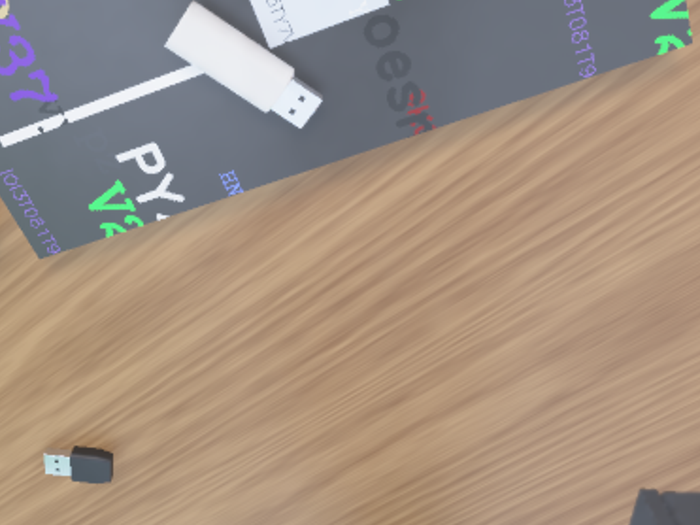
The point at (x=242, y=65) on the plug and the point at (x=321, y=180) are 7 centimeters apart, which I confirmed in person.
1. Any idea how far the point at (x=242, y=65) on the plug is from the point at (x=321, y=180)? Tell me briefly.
7 centimeters
